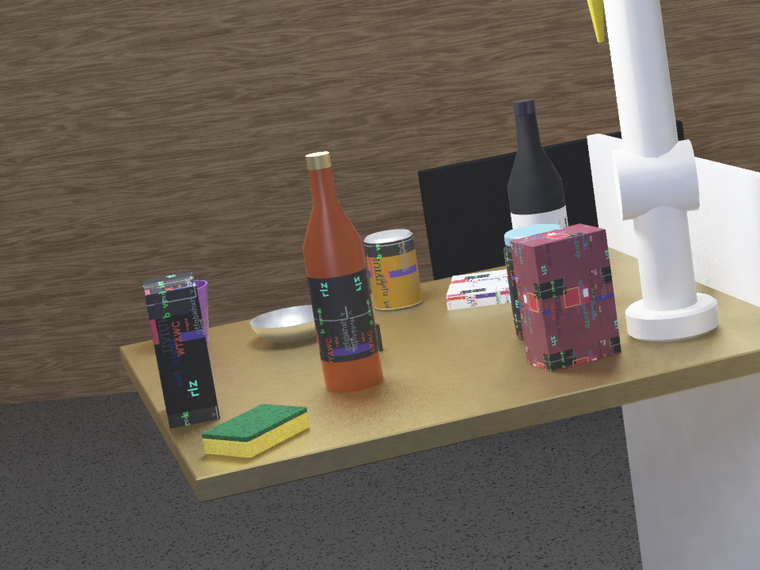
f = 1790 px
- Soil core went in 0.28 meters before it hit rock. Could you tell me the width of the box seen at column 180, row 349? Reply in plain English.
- About 0.06 meters.
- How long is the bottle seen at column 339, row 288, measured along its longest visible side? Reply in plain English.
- Maybe 0.3 meters.
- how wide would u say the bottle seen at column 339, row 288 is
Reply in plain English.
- I'd say 0.07 meters.
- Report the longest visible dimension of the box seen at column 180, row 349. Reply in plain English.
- Roughly 0.19 meters.
